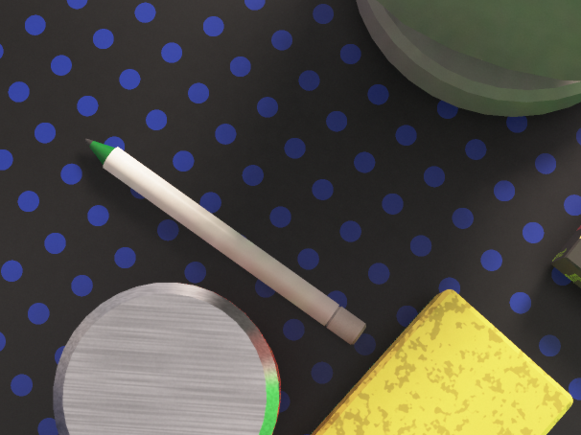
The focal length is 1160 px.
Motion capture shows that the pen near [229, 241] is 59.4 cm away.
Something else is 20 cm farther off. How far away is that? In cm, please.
79.4
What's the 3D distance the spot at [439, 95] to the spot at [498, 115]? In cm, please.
3.3
